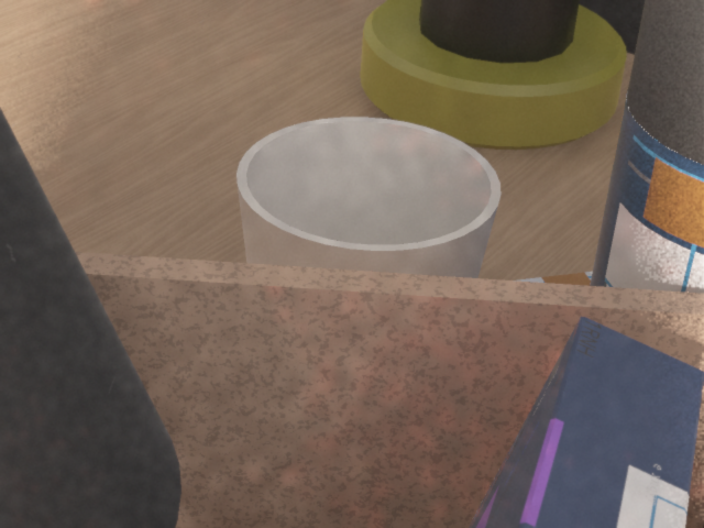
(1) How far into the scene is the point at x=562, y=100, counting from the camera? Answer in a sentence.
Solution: The depth is 63.1 cm.
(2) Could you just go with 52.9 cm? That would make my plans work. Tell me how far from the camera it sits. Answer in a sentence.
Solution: It's roughly 63.1 cm from the lens.
